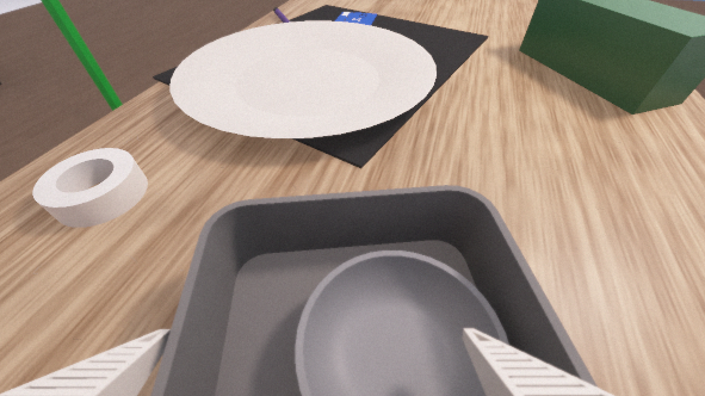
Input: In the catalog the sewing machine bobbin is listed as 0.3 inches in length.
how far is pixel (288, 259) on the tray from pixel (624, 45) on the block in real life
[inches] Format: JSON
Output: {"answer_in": 13.1}
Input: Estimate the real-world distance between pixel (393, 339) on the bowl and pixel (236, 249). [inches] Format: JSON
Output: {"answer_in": 3.4}
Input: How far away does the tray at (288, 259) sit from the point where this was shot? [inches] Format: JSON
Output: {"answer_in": 6.5}
